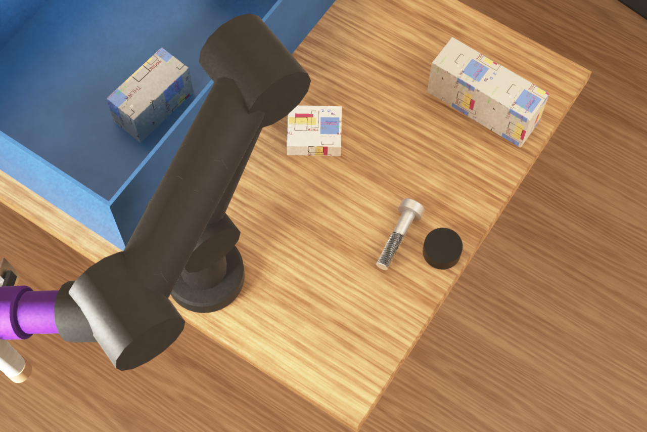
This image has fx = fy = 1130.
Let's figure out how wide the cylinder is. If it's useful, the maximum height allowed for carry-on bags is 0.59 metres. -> My estimate is 0.06 metres.
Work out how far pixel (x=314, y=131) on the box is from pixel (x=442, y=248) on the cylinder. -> approx 0.27 metres
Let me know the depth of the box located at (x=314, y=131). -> 1.76 metres or so.
